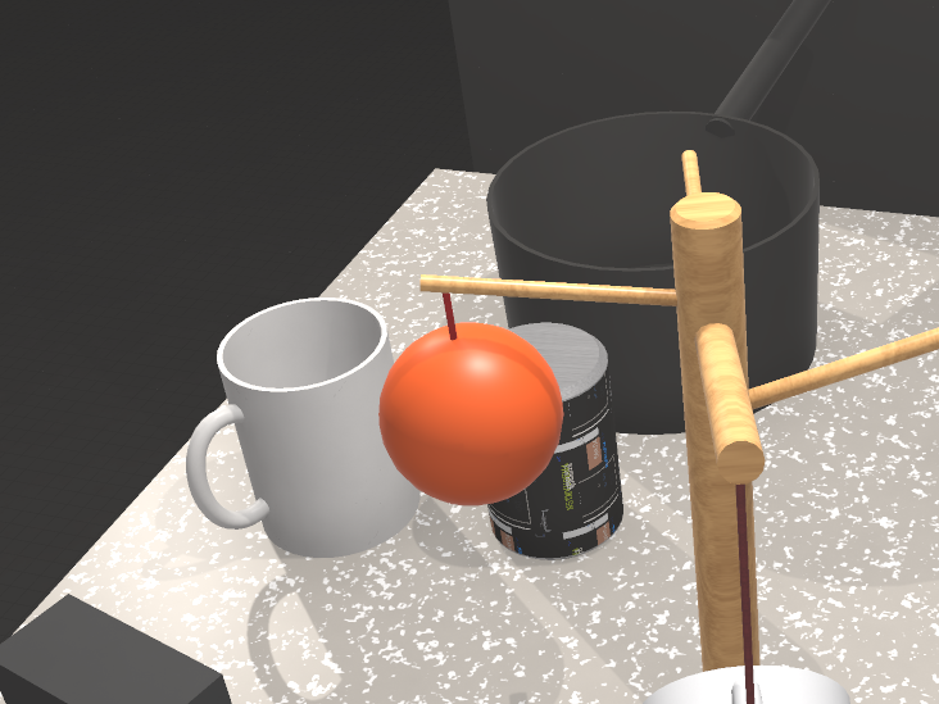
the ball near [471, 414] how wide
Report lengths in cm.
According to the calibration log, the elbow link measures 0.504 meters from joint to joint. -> about 6.5 cm
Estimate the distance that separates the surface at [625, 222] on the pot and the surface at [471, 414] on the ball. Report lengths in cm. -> about 54.4 cm
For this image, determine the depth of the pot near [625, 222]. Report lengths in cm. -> about 107.2 cm
